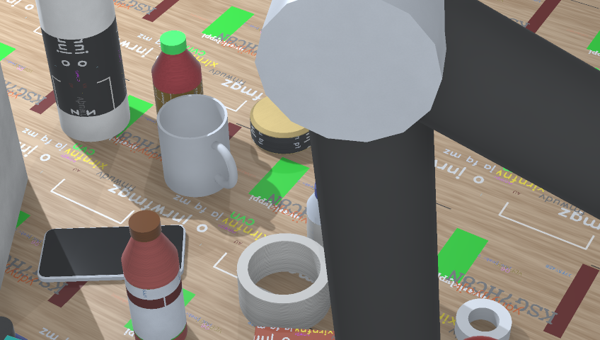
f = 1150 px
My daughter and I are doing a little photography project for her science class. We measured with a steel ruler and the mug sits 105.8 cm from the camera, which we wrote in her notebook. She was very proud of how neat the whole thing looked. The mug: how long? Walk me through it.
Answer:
Depth ≈ 105.8 cm, as given
Edge pixels: (186, 95), (204, 195)
Span in pixels = √((204 − 186)² + (195 − 95)²) = 102 px
Real span = depth × span in pixels / focal length = 105.8 × 102 / 1150 = 9.4 cm
